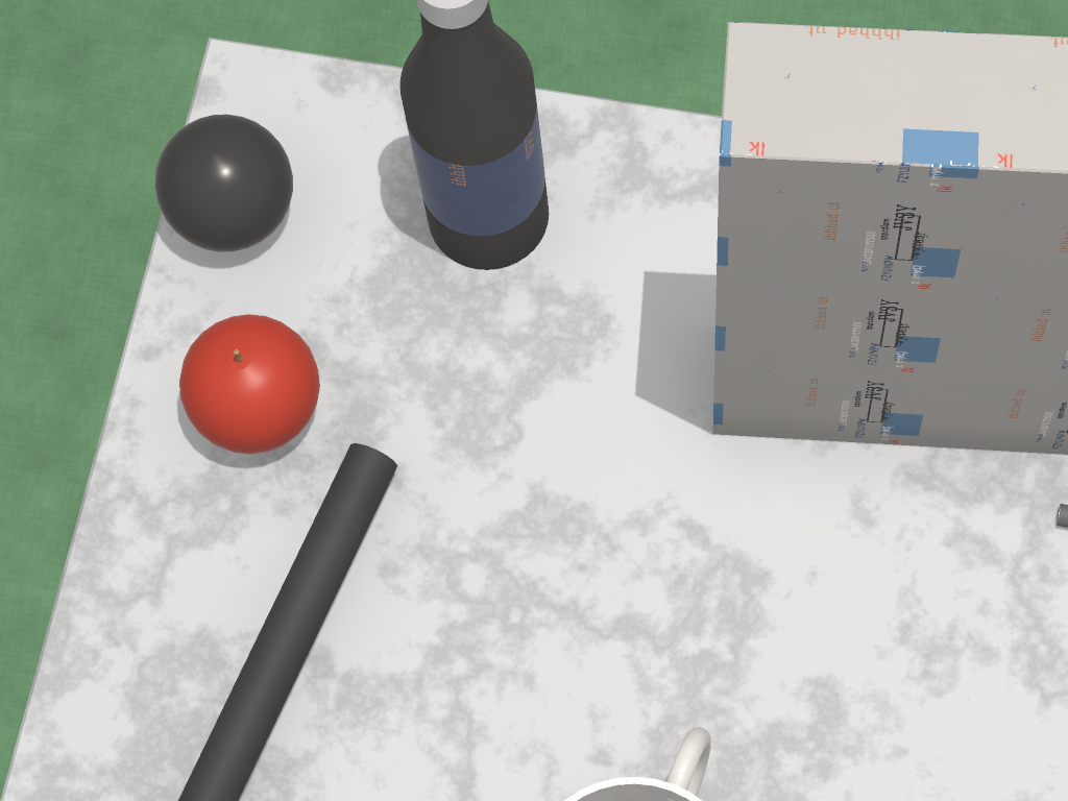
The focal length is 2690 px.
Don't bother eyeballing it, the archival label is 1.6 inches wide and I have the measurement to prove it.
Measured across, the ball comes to 2.6 inches.
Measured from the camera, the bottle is 46.8 inches away.
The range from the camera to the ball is 50.1 inches.
